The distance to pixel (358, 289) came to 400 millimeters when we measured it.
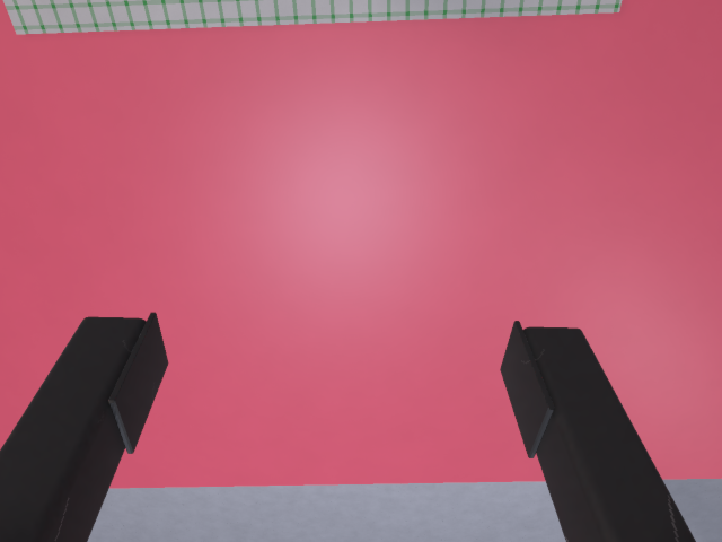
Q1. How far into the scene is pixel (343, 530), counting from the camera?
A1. 1905 millimeters

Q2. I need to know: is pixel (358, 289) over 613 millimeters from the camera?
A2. no

